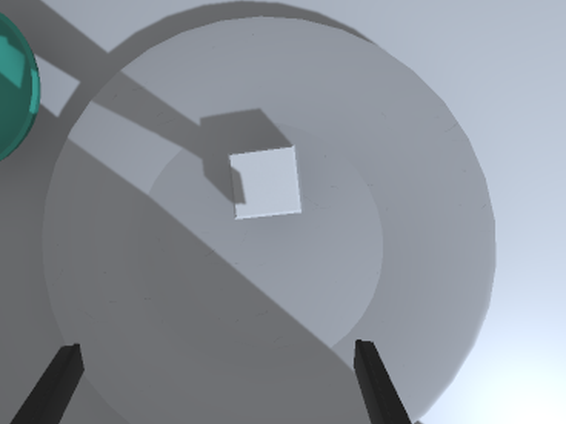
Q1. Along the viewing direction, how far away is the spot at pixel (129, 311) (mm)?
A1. Around 242mm.

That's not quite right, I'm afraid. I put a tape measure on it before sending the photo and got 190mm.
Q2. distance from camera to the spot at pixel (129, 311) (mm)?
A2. According to the information above, 190mm.

